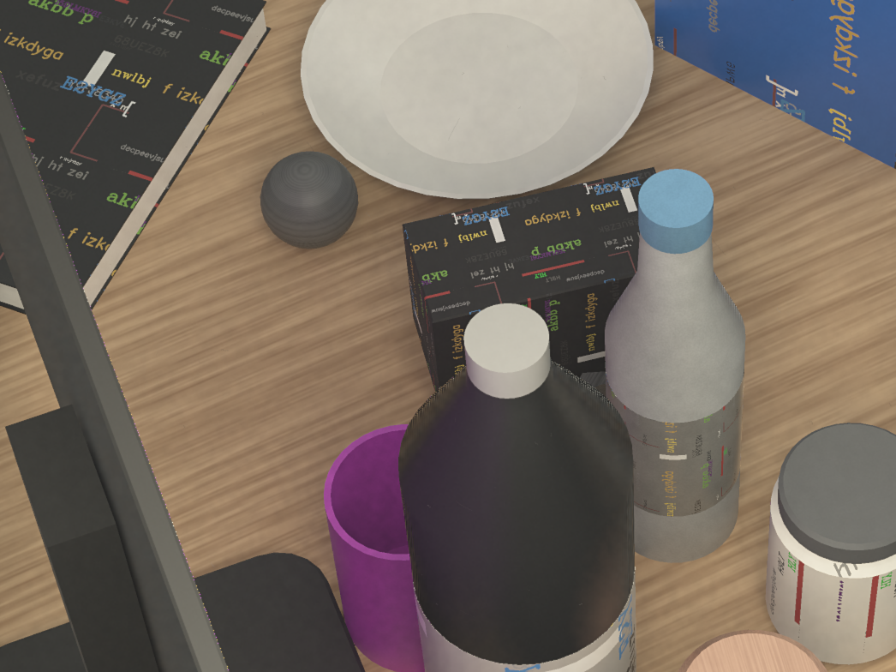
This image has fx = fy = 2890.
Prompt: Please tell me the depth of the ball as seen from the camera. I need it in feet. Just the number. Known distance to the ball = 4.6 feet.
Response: 4.6

